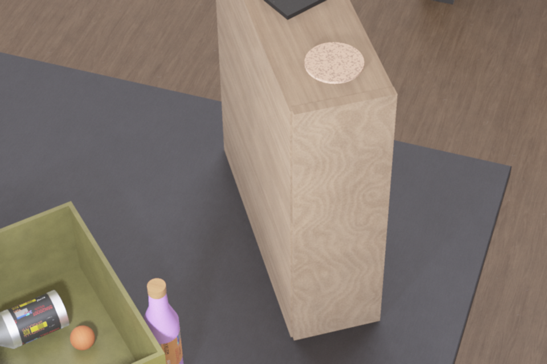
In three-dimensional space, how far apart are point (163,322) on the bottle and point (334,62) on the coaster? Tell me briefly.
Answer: Just about 0.52 m.
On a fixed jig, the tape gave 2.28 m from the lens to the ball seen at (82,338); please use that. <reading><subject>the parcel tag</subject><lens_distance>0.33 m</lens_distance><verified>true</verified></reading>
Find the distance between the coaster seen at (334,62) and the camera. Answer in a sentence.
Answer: It's 2 m away.
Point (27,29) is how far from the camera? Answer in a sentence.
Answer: It's 4.19 m away.
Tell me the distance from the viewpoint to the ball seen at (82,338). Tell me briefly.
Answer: Using the given value, 2.28 m.
